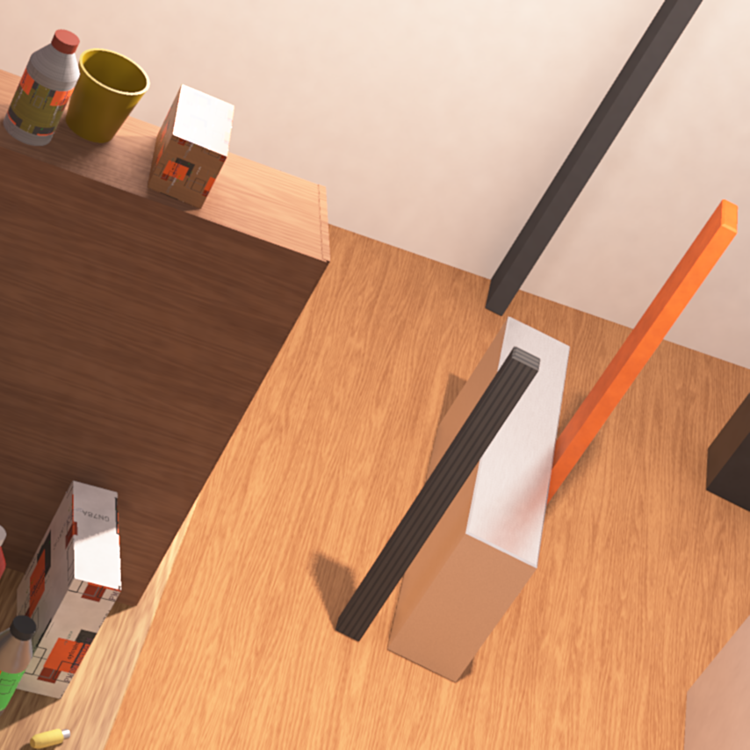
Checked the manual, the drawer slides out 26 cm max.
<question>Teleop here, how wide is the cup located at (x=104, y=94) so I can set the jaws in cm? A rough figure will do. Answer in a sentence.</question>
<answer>I'd estimate 7 cm.</answer>
